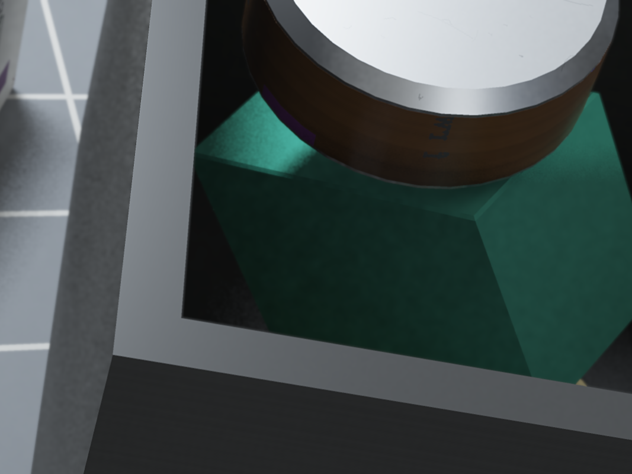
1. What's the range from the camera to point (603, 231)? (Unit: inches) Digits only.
18.9
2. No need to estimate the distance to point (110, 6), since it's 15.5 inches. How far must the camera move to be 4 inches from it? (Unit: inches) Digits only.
11.5
